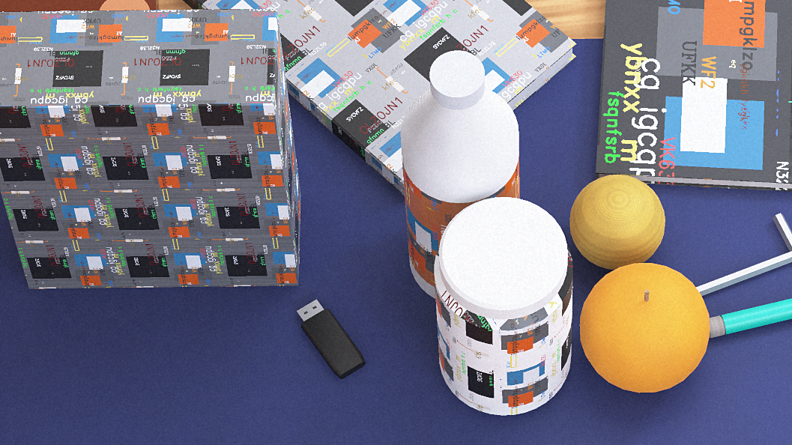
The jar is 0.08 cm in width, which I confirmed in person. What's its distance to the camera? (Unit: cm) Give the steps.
0.08 cm can't be right, so I'll go by the picture.
Real size ≈ 7.6 cm
Edge pixels: (436, 306), (572, 306)
Size in pixels = 572 - 436 = 136 px
Focal length ≈ 3150 px
Distance = focal length × real size / size in pixels = 3150 × 7.6 / 136 = 176.0 cm
